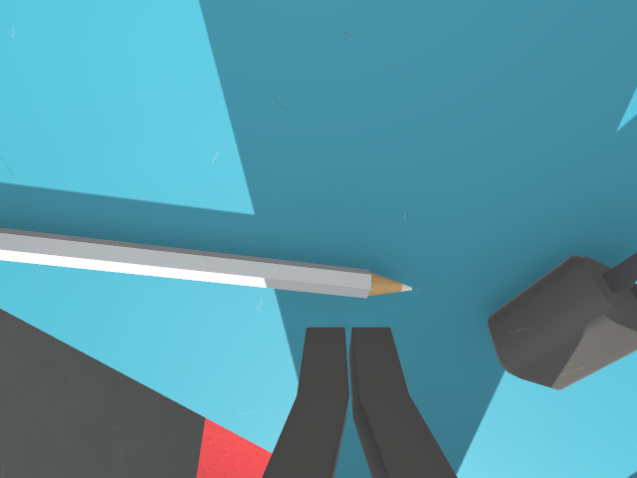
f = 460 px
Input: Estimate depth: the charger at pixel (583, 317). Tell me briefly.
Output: Depth: 12.7cm.
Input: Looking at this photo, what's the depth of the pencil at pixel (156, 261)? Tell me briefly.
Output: The pencil at pixel (156, 261) sits about 12.8cm away.
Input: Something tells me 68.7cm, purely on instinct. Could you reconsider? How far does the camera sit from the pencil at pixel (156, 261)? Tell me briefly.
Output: Somewhere near 12.8cm.
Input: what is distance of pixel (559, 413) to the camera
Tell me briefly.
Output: 22.2cm.
